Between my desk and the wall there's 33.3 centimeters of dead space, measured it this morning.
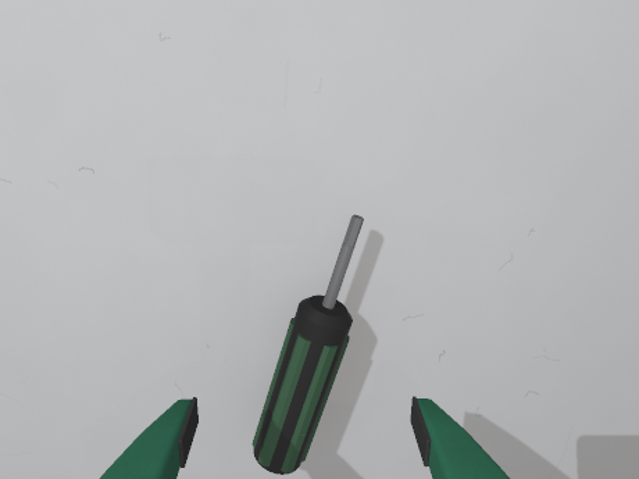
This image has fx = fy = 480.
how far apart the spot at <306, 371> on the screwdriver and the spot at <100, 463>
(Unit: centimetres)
10.9 cm
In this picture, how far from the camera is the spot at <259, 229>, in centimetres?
17 cm
